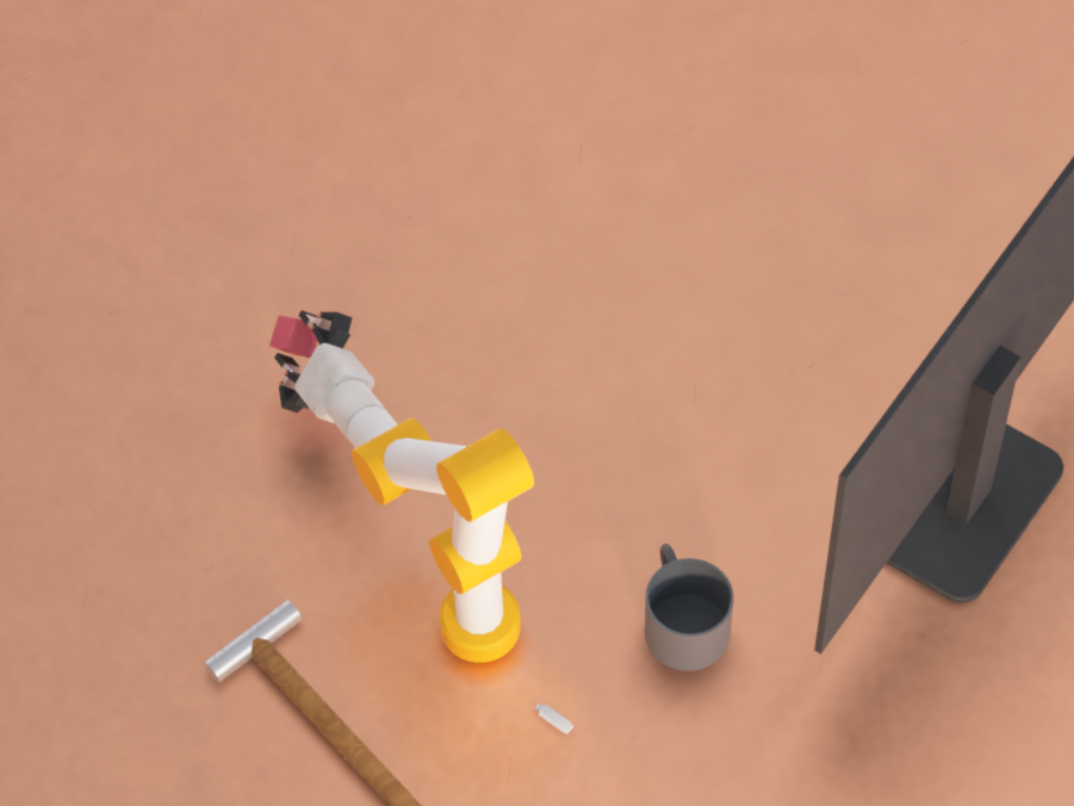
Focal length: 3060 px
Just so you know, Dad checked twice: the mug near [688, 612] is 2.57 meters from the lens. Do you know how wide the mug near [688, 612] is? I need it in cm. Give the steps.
Depth ≈ 257.0 cm (your figure)
Edge pixels: (645, 604), (731, 612)
Apparent size = √((731 - 645)² + (612 - 604)²) = 86 px
Actual size = depth × apparent size / focal length = 257.0 × 86 / 3060 = 7.2 cm
